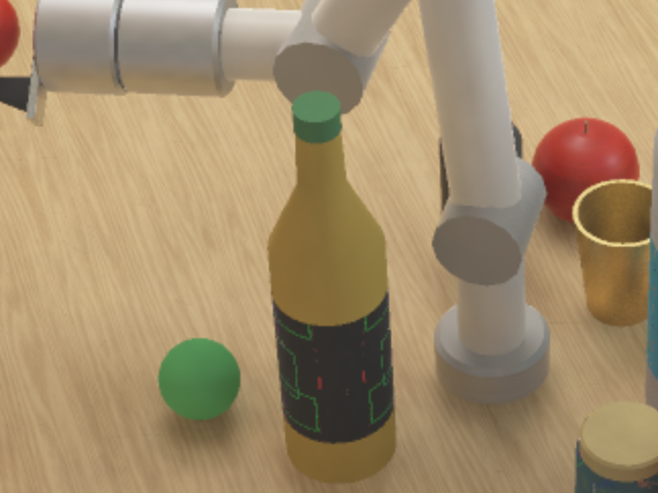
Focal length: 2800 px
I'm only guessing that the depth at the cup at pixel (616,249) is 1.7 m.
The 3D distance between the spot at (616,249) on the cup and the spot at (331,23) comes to 0.28 m.
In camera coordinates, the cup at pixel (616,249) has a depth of 1.93 m.
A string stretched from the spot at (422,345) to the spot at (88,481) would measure 0.26 m.
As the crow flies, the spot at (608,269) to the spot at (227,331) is 0.28 m.
